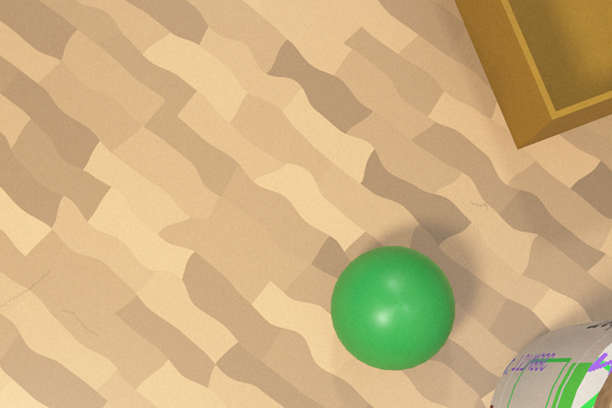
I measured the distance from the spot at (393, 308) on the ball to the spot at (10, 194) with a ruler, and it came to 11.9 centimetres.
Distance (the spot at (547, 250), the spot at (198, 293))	10.4 centimetres
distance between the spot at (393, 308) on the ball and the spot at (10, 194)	11.9 centimetres
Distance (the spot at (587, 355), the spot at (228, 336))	11 centimetres
